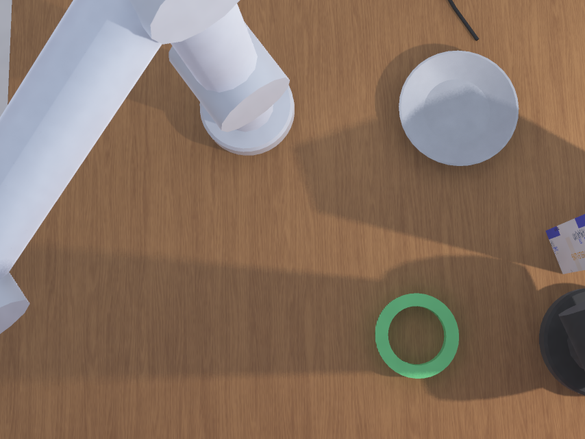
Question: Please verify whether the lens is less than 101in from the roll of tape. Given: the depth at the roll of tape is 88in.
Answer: Yes.

